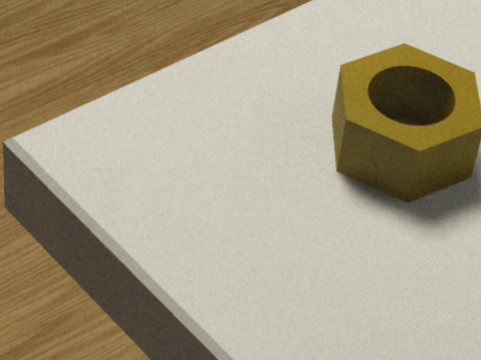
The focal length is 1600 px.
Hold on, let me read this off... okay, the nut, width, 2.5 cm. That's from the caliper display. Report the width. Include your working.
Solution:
Real size = 2.5 cm, as given
There's nothing to calculate: the width is 2.5 cm.
